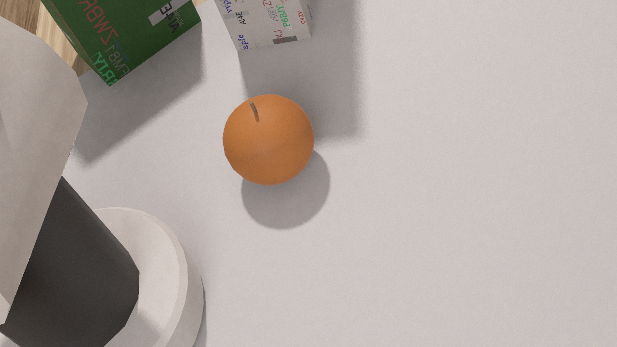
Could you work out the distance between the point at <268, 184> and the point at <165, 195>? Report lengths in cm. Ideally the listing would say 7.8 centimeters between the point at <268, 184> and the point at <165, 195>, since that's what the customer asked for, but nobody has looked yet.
8.8 centimeters
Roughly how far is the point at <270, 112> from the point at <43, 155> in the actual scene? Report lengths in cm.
17.3 centimeters
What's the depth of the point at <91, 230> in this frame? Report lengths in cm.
40.8 centimeters
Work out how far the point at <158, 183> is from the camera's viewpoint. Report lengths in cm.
54.9 centimeters
